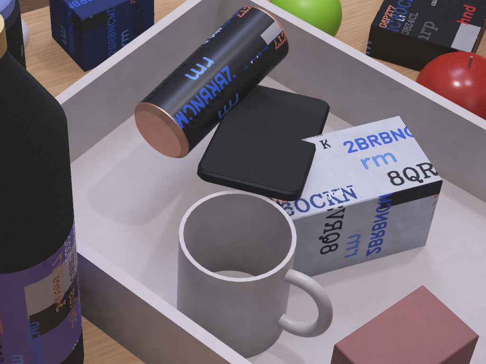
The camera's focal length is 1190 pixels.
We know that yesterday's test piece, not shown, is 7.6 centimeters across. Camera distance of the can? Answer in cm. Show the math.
Real size ≈ 5.2 cm
Edges: (188, 57), (236, 105)
Size in the image = sqrt((236 - 188)^2 + (105 - 57)^2) = 68 px
Distance = focal length * real size / size in the image = 1190 * 5.2 / 68 = 91.0 cm
